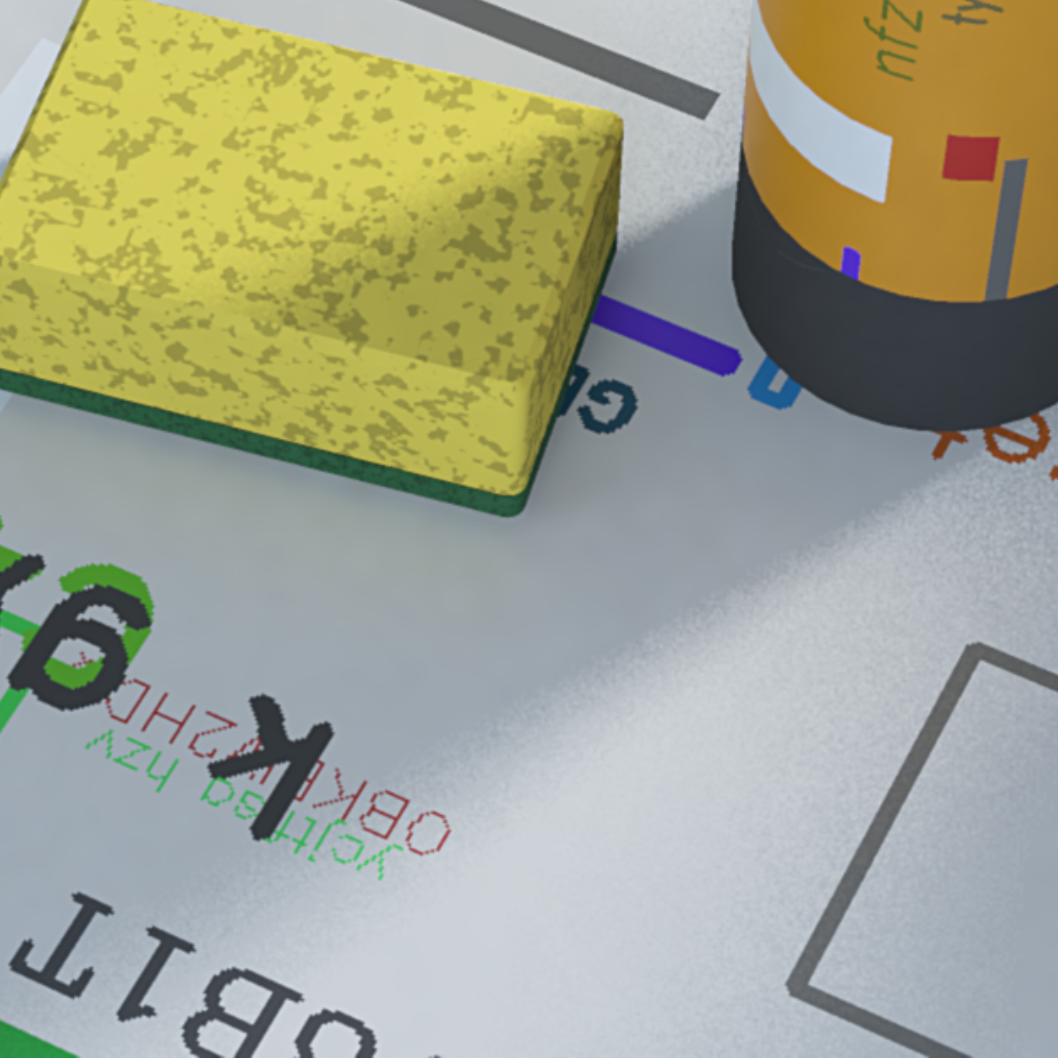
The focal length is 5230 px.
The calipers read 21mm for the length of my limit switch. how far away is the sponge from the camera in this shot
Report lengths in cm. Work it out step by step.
Actual span: about 11.2 cm
Edges: (3, 175), (590, 322)
Span in pixels = sqrt((590 - 3)^2 + (322 - 175)^2) = 605 px
Distance from the camera = focal length * actual span / span in pixels = 5230 * 11.2 / 605 = 96.8 cm
